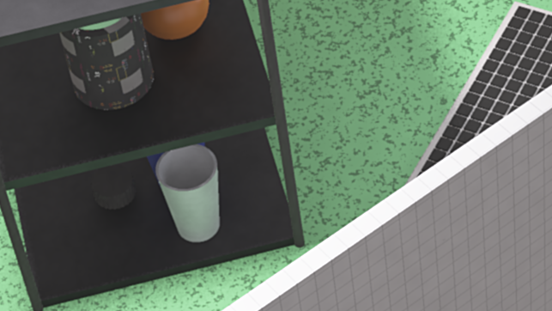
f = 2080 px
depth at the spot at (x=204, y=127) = 2.19 meters
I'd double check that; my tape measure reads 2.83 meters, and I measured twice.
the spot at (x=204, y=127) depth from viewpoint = 2.83 meters
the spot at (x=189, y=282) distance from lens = 3.02 meters
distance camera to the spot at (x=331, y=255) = 2.32 meters
